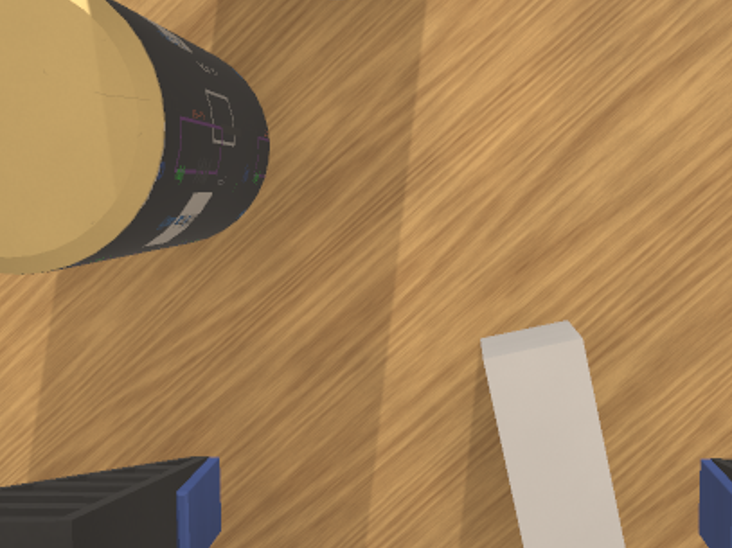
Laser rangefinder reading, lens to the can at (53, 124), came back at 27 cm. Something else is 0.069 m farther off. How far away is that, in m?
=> Going by the figure you gave, it's 0.339 m.
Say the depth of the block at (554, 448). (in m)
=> The camera is 0.374 m from the block at (554, 448).
